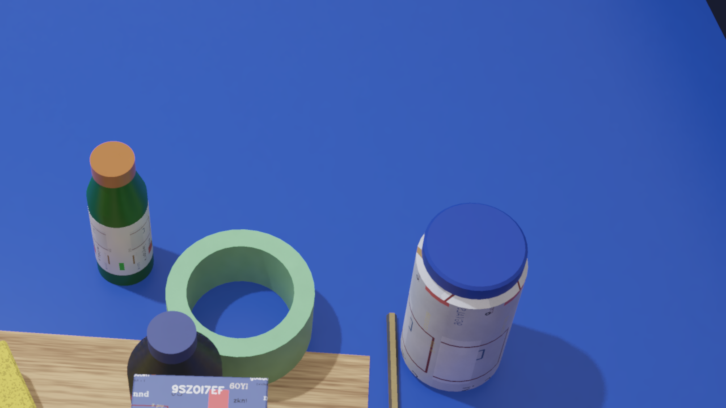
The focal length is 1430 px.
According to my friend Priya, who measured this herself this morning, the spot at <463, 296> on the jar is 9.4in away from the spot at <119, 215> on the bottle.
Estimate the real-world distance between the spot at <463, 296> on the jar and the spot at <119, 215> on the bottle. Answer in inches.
9.4in.
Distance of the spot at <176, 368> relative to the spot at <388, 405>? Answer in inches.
~7.5in.
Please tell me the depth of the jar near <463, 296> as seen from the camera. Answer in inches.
~35in.
